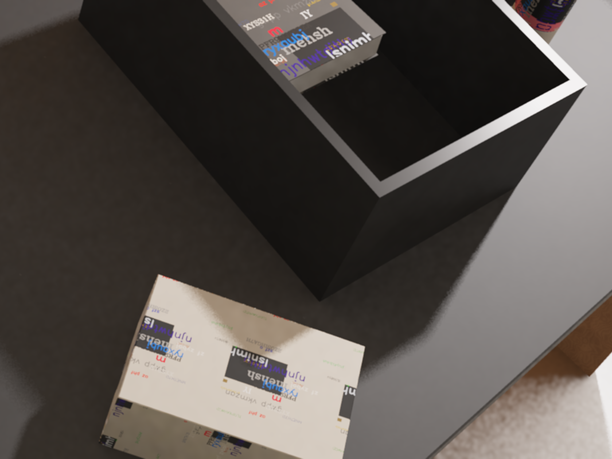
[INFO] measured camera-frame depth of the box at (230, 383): 121 cm.
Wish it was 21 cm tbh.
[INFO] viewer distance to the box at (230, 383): 121 cm.
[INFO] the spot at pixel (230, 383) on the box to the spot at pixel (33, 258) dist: 24 cm.
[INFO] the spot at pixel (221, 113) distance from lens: 139 cm.
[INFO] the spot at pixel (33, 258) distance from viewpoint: 133 cm.
